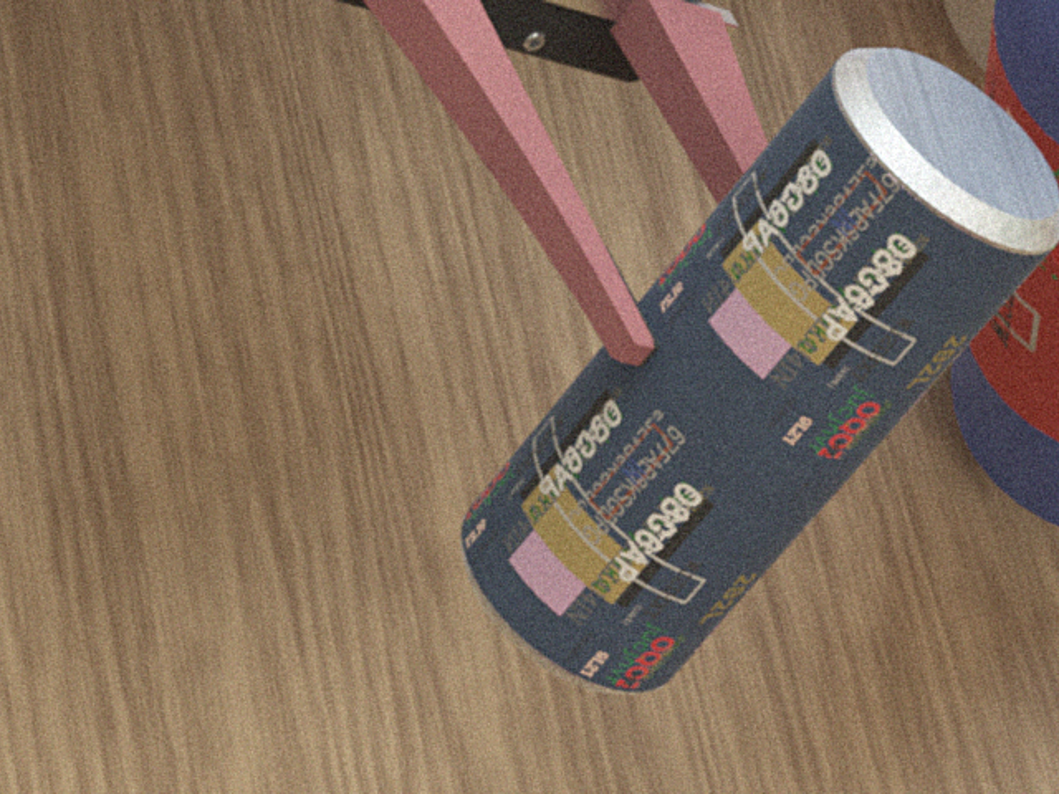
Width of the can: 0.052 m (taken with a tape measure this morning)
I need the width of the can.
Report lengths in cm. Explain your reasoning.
Physical span = 5.2 cm (as stated)
No estimate is needed, so the answer is 5.2 cm.
